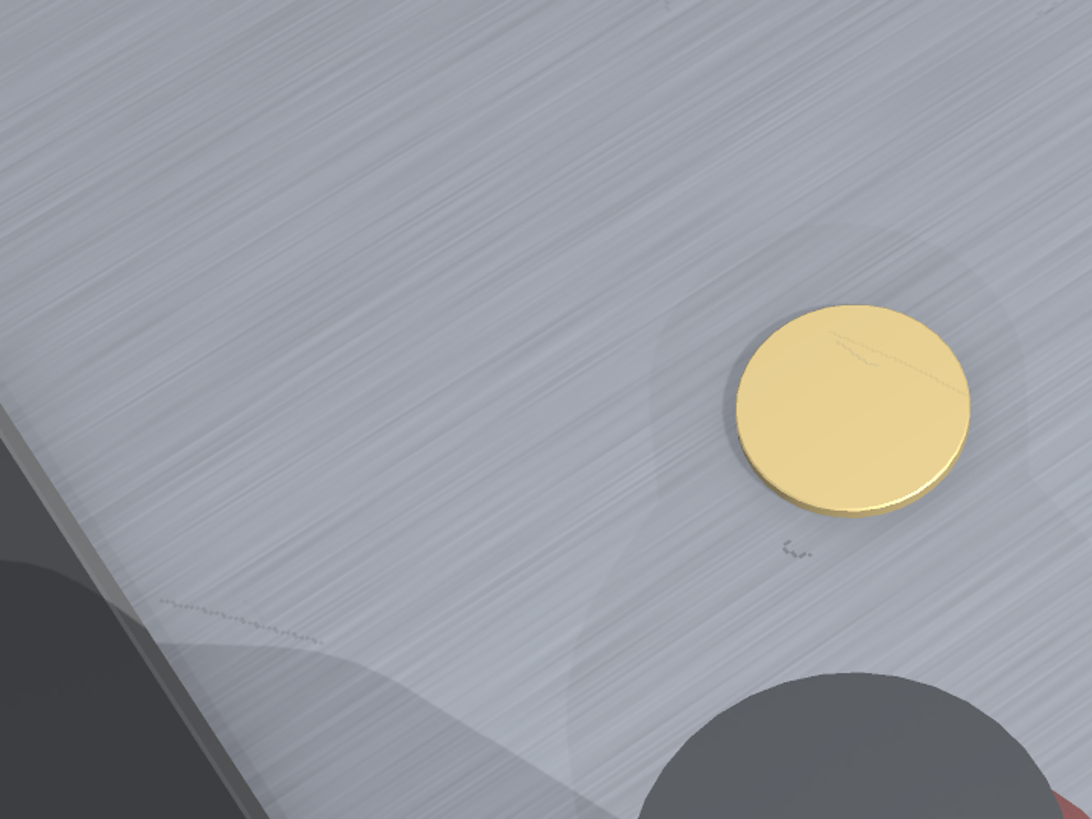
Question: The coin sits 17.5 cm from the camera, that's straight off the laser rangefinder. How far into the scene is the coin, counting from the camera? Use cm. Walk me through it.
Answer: Distance ≈ 17.5 cm (your figure)
There's nothing to calculate: the depth is 17.5 cm.
